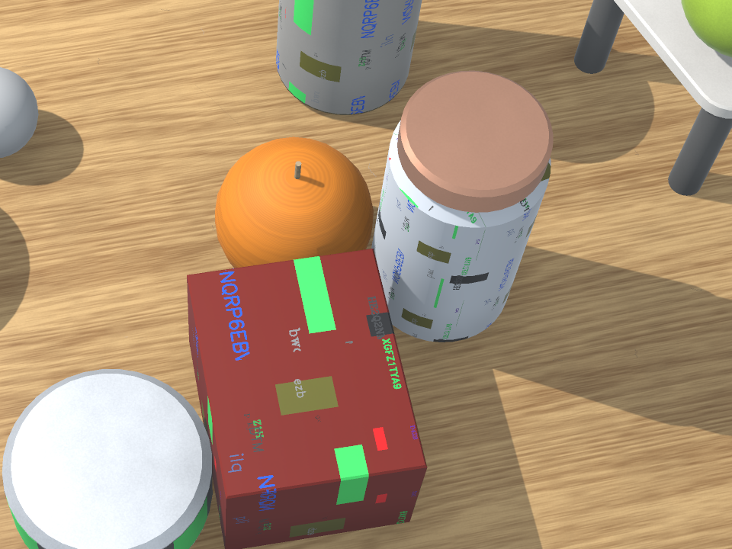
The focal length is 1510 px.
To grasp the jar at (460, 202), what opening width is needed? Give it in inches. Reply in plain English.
The span of the jar at (460, 202) from edge to edge is 2.5 inches.

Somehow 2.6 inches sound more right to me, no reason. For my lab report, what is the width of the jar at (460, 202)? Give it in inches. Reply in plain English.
The span of the jar at (460, 202) from edge to edge is 2.5 inches.

